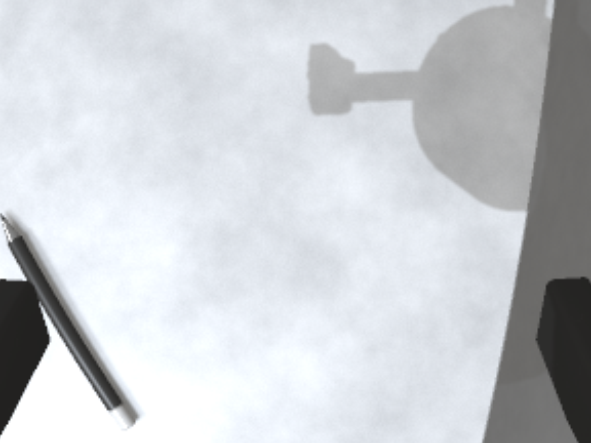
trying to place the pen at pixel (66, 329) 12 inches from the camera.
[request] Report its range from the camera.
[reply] 13.9 inches
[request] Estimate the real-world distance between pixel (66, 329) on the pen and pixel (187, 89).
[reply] 6 inches
